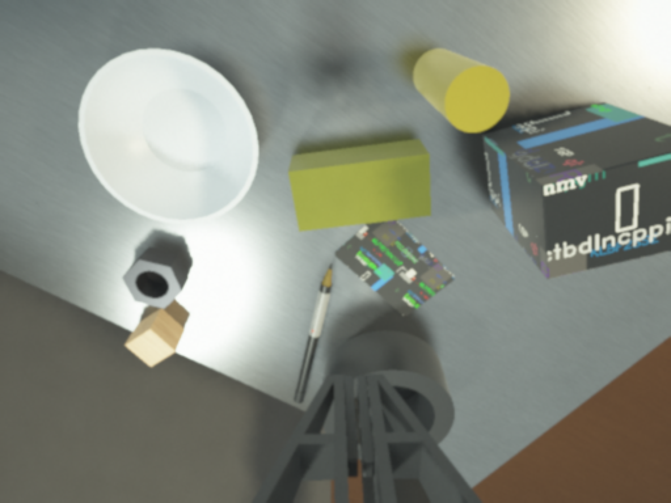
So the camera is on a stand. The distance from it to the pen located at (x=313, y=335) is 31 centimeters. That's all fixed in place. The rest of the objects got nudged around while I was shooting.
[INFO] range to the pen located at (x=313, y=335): 31 centimeters
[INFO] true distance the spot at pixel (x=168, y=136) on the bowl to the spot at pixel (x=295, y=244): 10 centimeters
